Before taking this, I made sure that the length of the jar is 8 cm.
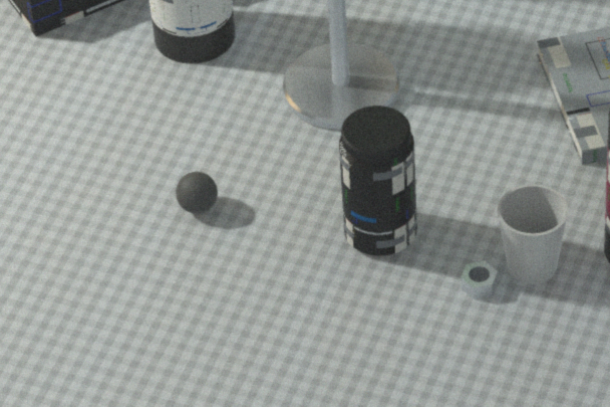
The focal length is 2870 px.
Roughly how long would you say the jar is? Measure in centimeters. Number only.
8
